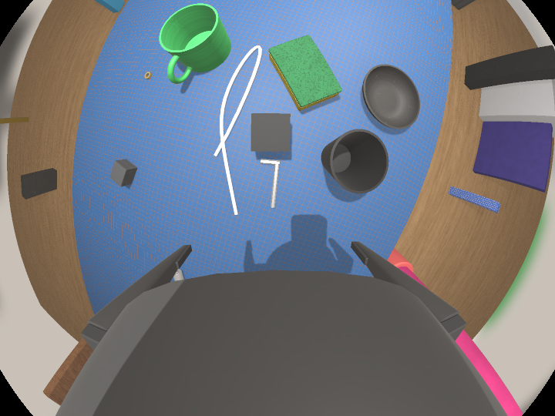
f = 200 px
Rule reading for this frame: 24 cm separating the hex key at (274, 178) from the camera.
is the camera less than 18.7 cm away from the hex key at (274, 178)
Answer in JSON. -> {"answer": false}
